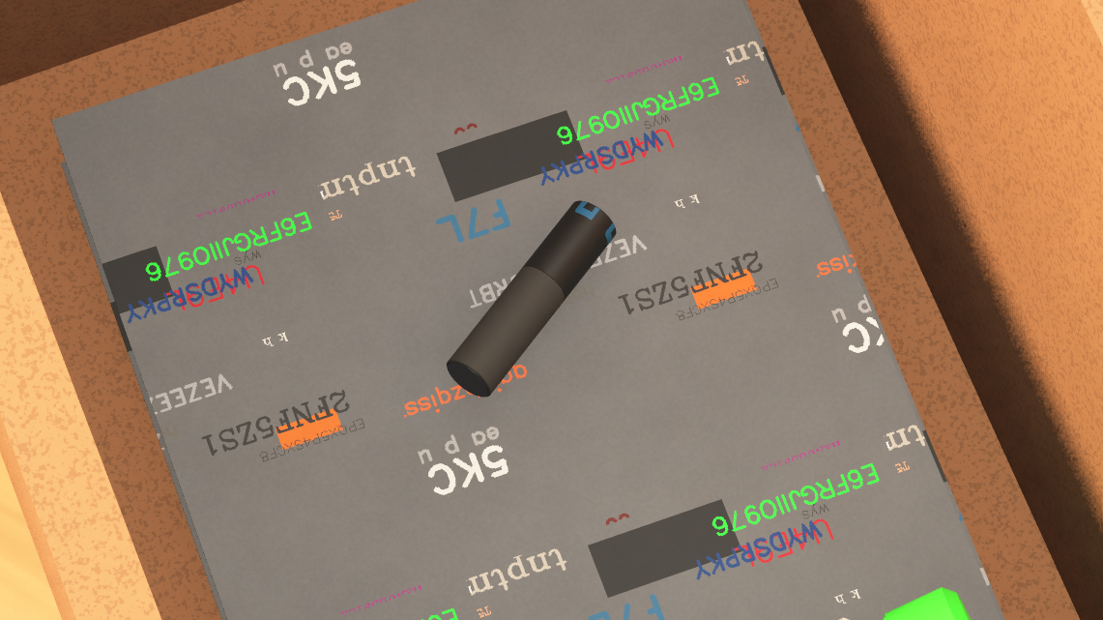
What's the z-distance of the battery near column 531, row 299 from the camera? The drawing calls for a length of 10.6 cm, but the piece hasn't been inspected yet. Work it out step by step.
Actual size ≈ 4.5 cm
Edge pixels: (462, 386), (601, 210)
Size in pixels = √((601 - 462)² + (386 - 210)²) = 224 px
Focal length ≈ 3990 px
Distance from the camera = focal length · actual size / size in pixels = 3990 · 4.5 / 224 = 80.2 cm
